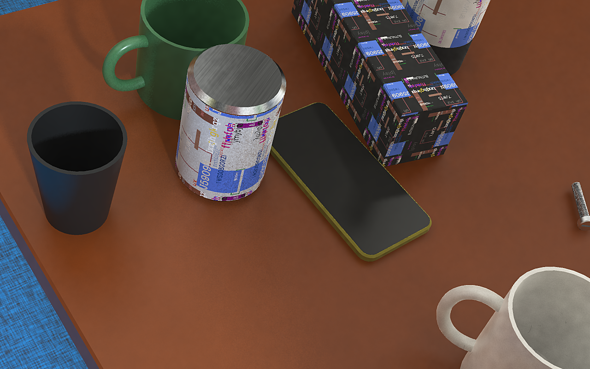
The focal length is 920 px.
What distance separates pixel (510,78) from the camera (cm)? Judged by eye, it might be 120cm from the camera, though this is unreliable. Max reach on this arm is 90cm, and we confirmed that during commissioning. Approx. 90.5 cm.
